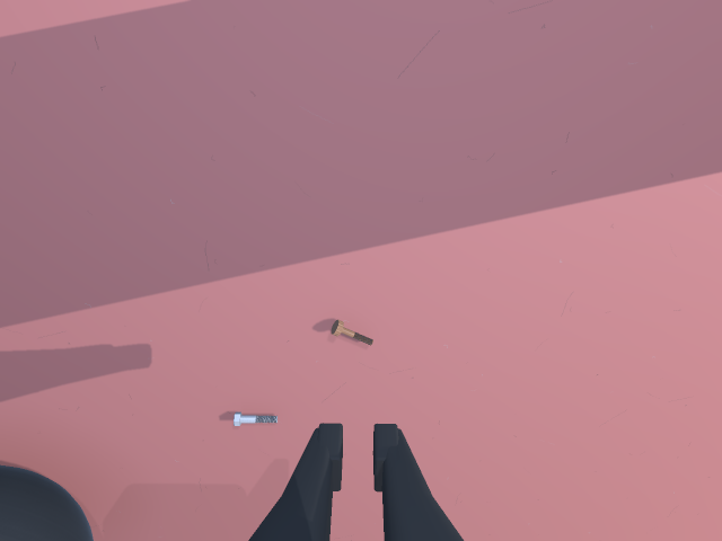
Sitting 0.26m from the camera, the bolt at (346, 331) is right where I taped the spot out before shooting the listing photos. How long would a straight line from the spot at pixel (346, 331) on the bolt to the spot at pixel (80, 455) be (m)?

Approx. 0.214m

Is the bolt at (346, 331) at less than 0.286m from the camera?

Yes

